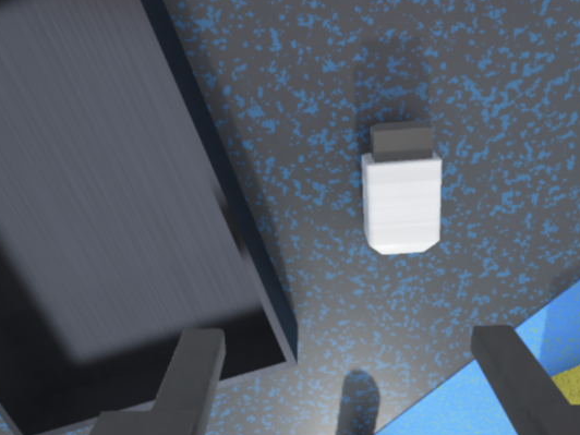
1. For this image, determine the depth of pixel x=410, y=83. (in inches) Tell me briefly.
Around 7.3 in.
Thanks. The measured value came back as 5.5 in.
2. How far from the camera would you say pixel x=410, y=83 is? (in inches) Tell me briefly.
It's 5.5 in.
